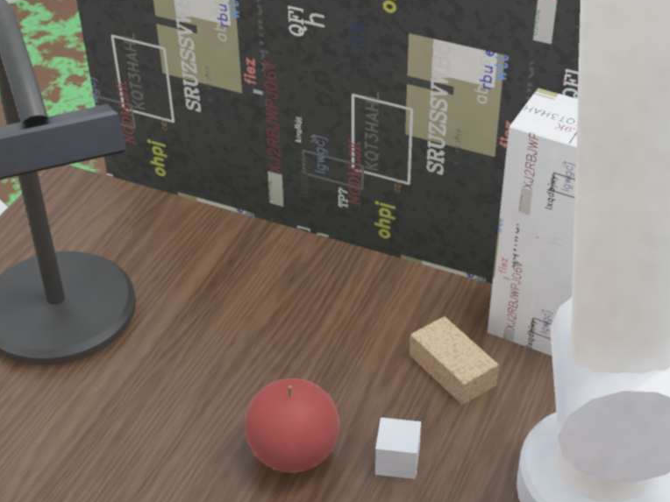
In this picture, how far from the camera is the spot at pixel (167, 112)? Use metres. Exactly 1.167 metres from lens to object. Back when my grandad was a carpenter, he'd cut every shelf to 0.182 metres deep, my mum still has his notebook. 1.167 metres
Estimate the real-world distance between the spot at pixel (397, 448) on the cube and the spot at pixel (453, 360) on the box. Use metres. 0.098 metres
